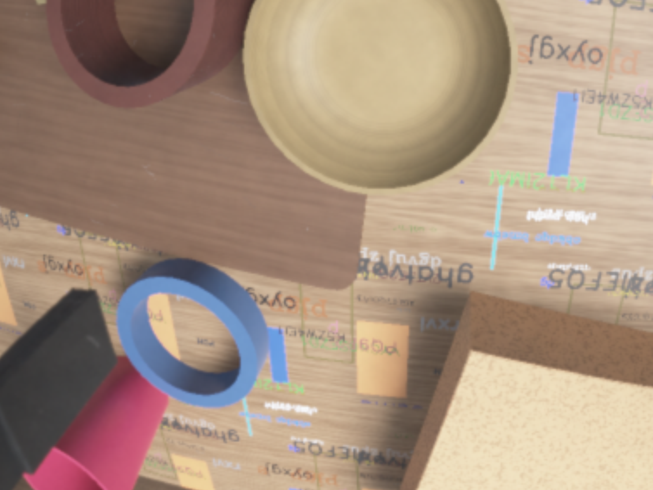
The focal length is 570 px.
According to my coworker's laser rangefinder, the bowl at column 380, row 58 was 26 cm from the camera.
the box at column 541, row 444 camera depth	28 cm.
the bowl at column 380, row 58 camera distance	26 cm.
